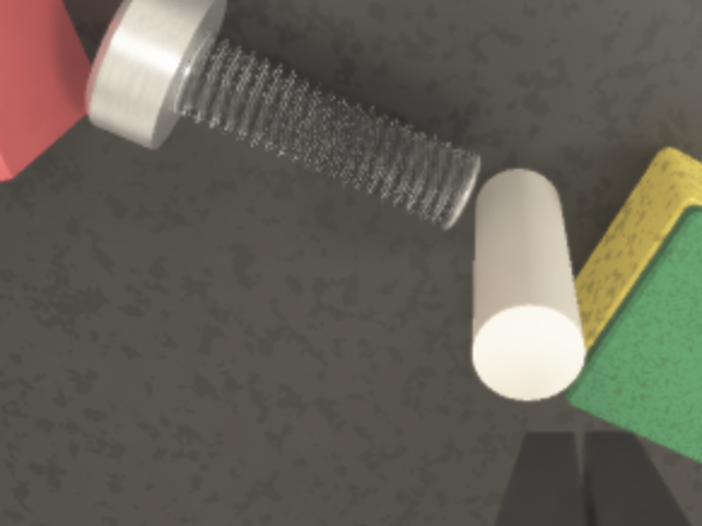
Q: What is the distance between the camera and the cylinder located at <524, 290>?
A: 7.2 in
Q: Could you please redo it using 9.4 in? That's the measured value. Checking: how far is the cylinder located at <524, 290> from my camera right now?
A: 9.4 in
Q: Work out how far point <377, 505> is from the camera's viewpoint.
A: 15 in
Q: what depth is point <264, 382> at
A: 14.2 in
